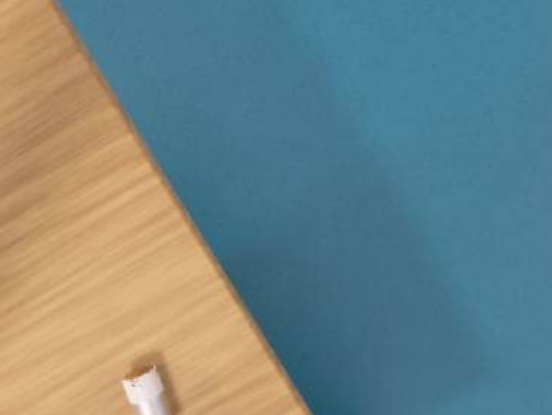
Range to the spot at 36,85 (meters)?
I'd estimate 0.348 m.
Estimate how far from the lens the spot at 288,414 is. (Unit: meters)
It's roughly 0.367 m from the lens.
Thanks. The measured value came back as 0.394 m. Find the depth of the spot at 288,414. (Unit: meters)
The camera is 0.394 m from the spot at 288,414.
